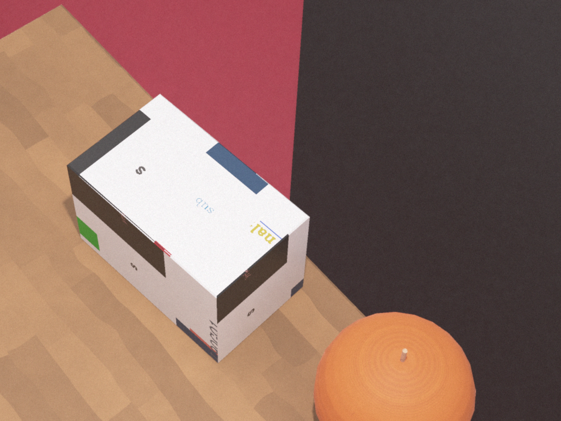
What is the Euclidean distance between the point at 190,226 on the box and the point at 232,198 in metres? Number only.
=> 0.028
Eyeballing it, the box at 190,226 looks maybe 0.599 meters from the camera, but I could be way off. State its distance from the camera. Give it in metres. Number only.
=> 0.656
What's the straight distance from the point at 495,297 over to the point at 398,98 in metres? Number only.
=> 0.198
